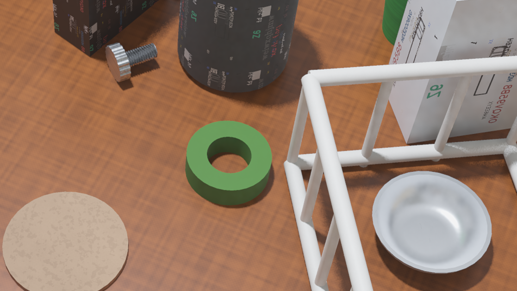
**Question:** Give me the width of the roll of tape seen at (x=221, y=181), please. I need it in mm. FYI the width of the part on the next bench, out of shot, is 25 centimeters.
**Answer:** 60 mm

